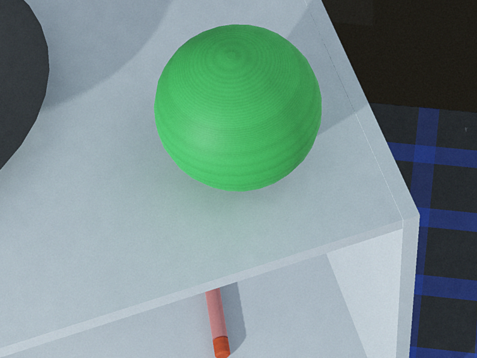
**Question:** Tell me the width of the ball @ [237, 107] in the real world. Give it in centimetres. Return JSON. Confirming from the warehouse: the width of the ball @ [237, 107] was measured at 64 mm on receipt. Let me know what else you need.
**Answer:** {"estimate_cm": 6.4}

